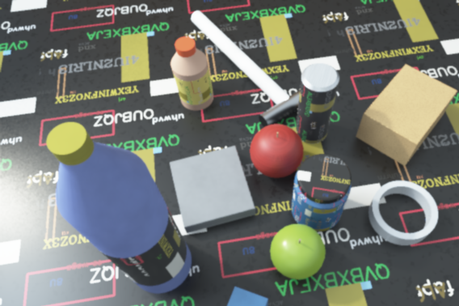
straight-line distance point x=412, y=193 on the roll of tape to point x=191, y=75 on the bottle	38.5 centimetres
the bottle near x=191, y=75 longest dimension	12.4 centimetres
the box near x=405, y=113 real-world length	14.3 centimetres
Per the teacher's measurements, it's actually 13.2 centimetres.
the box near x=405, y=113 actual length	13.2 centimetres
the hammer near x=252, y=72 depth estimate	66.6 centimetres
